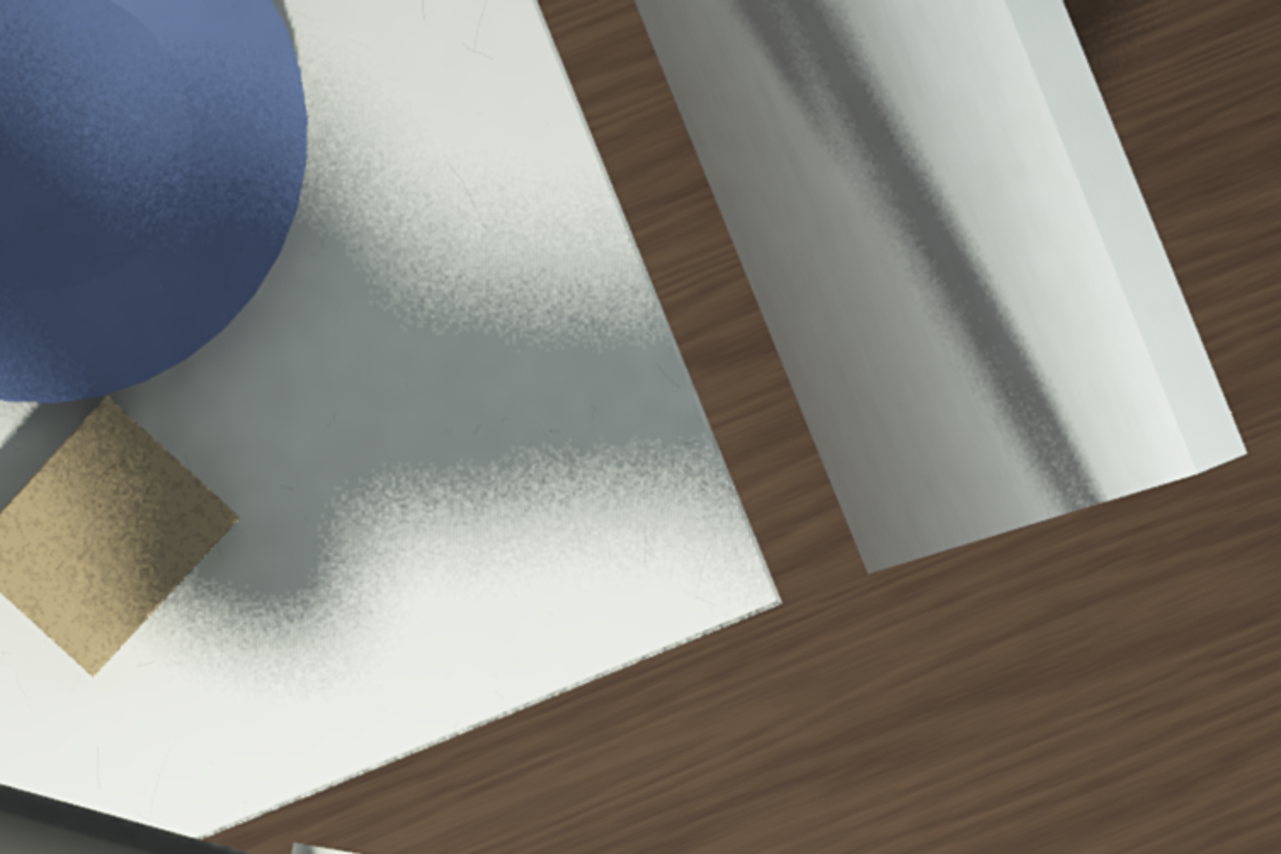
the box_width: 0.09 m
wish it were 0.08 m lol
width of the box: 0.09 m
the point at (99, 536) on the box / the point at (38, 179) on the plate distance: 0.16 m
